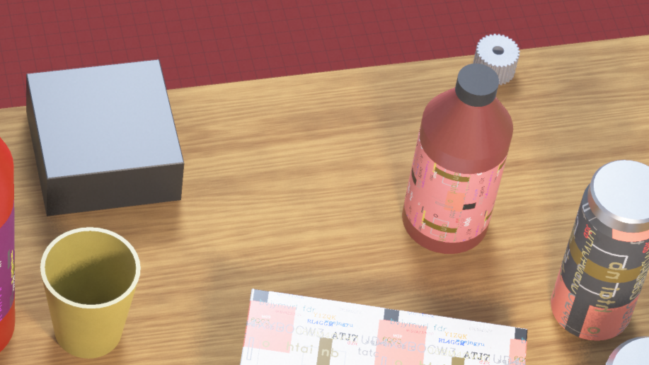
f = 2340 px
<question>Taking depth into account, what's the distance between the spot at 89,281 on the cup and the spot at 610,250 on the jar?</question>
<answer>1.2 feet</answer>
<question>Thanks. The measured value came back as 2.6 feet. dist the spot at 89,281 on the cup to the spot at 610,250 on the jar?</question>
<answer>2.6 feet</answer>
